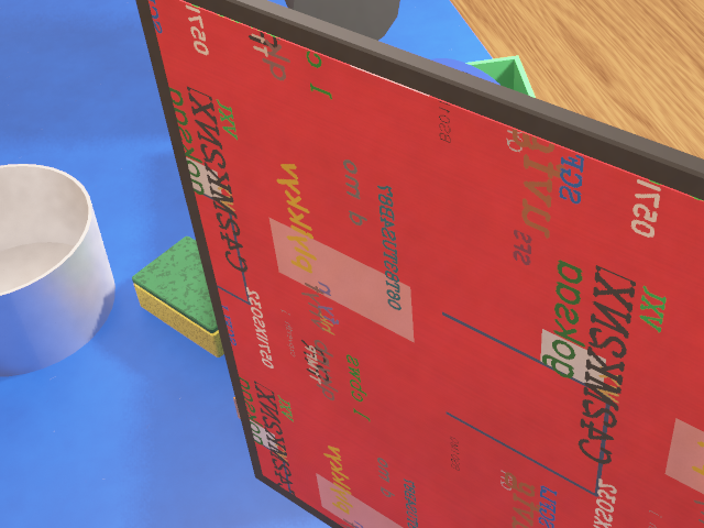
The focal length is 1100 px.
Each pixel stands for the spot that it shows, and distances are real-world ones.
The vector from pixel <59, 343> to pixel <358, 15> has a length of 0.409 meters.
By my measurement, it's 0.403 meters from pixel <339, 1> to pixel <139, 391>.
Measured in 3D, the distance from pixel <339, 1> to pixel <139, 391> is 0.403 meters.
